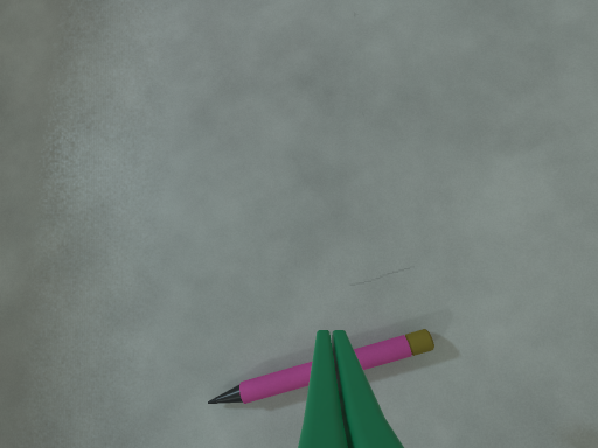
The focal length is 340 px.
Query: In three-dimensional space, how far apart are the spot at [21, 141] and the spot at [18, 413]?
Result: Approx. 6.4 inches
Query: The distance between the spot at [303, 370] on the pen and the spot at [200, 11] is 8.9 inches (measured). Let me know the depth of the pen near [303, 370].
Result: Approx. 6.6 inches
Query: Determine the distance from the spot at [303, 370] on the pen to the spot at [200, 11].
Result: 8.9 inches
